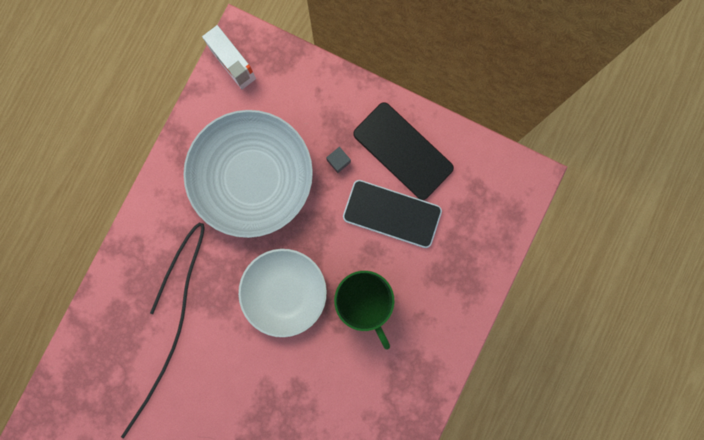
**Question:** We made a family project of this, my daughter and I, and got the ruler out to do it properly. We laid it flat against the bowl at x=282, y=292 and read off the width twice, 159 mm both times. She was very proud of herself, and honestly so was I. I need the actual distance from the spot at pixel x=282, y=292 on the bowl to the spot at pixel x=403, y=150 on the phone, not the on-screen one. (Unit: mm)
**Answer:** 350 mm

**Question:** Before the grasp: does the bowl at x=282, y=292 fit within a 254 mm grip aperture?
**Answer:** Yes

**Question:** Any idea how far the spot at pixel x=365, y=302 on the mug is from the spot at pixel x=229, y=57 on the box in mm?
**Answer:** 514 mm

